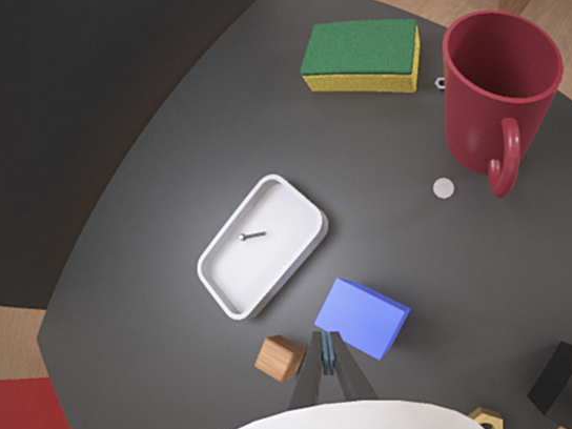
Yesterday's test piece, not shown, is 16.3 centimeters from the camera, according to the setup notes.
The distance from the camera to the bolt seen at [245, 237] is 31.5 centimeters.
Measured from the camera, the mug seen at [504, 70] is 19.8 centimeters away.
